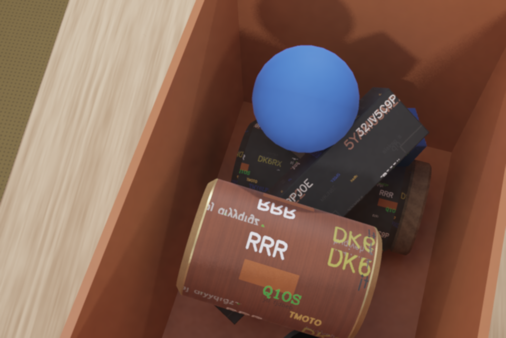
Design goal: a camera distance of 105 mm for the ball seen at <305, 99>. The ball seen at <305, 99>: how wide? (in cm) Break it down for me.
Depth ≈ 44.2 cm
Edges: (252, 99), (358, 99)
Apparent size = 358 − 252 = 106 px
Focal length ≈ 720 px
Actual size = depth × apparent size / focal length = 44.2 × 106 / 720 = 6.5 cm
